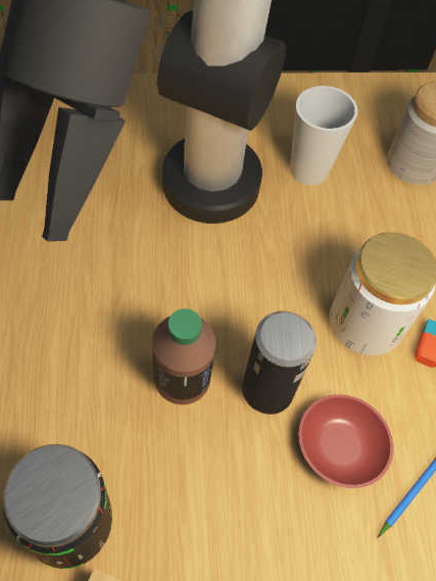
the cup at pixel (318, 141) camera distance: 31 in
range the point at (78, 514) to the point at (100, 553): 5 in
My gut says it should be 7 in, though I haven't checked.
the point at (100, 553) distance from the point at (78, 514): 5 in
